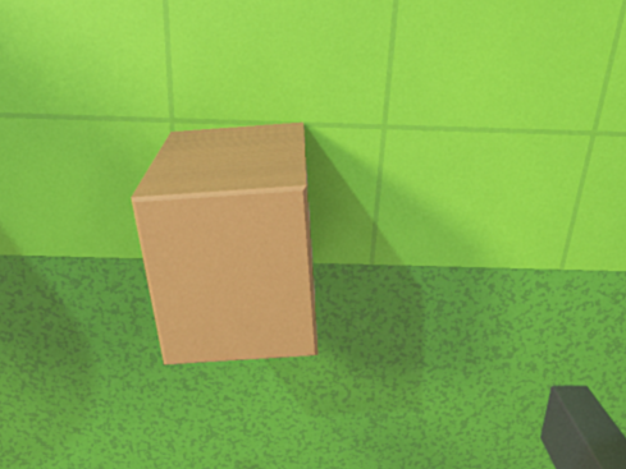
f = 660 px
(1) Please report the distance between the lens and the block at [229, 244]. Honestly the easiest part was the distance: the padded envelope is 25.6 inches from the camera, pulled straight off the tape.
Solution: About 5 inches
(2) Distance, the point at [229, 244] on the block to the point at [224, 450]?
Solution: About 4.2 inches
